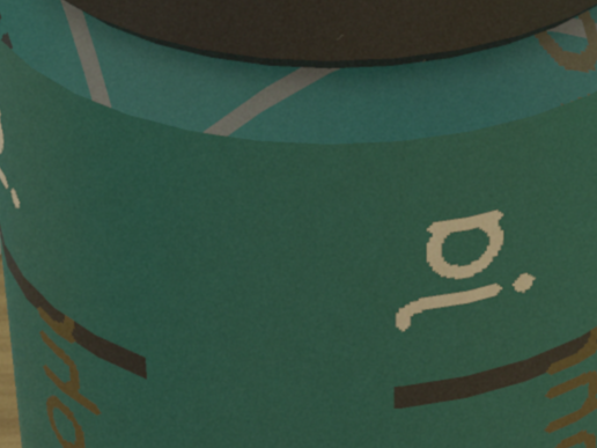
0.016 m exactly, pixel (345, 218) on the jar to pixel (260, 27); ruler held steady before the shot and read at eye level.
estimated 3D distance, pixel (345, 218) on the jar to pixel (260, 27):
0.016 m
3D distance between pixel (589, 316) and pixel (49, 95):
0.046 m
